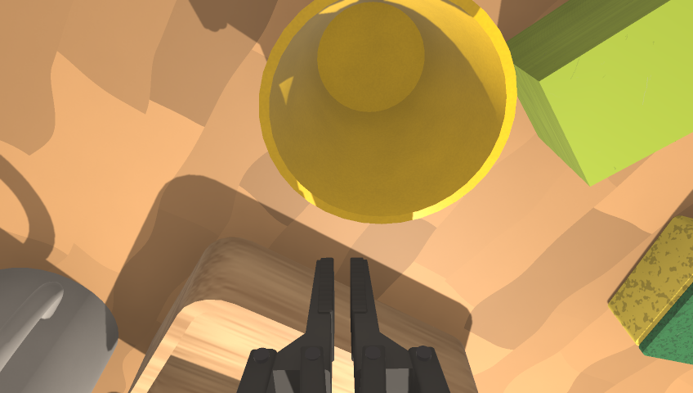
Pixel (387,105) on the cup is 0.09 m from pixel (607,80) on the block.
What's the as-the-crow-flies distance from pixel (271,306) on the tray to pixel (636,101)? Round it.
~0.18 m.

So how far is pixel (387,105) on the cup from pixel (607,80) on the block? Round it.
0.09 m.

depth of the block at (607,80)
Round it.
~0.16 m.

